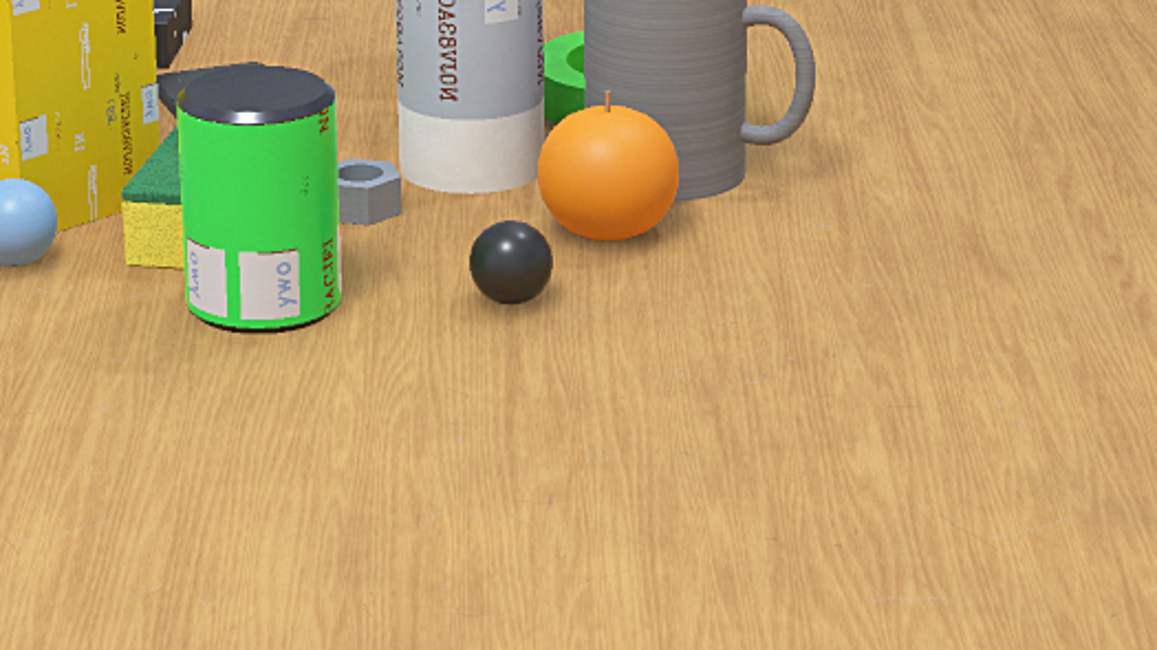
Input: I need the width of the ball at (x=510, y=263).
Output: 4 cm.
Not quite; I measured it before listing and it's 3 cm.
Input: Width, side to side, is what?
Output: 3 cm.
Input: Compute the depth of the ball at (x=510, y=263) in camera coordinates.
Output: 126 cm.
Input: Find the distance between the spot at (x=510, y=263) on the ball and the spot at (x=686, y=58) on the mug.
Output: 14 cm.
